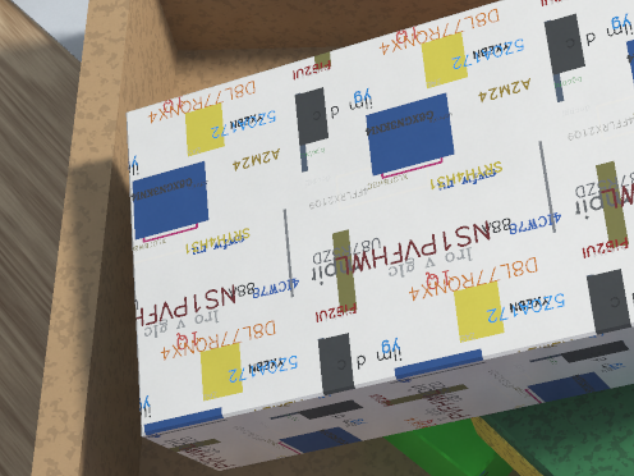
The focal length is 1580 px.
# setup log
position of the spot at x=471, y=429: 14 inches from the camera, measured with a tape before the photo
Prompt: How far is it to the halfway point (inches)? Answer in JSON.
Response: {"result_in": 7}

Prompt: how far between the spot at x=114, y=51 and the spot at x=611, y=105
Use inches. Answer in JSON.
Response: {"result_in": 5.2}

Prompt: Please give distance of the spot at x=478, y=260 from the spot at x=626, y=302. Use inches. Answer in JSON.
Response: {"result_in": 1.2}

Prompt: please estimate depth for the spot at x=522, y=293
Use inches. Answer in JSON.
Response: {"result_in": 11.7}

